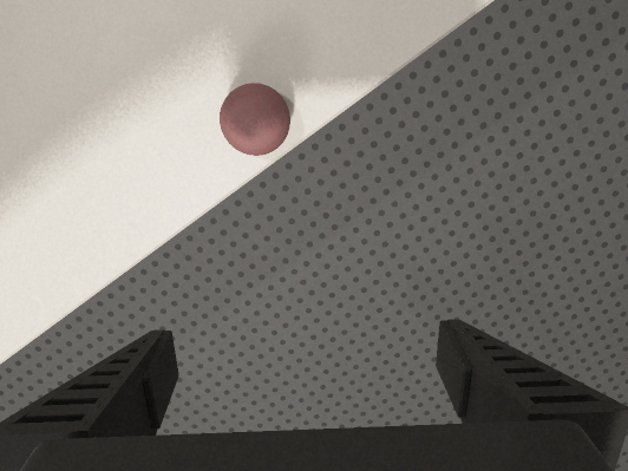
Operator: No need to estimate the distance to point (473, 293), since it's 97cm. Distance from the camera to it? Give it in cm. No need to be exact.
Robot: 97
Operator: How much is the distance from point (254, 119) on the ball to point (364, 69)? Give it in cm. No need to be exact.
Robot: 6
